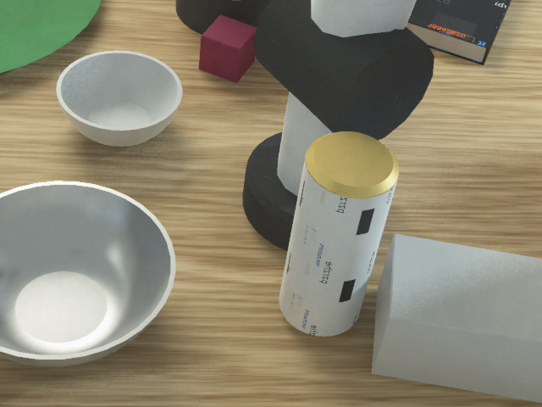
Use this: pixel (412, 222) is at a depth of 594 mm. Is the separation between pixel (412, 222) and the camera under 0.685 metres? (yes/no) Yes.
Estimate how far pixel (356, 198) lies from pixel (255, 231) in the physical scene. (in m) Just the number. 0.136
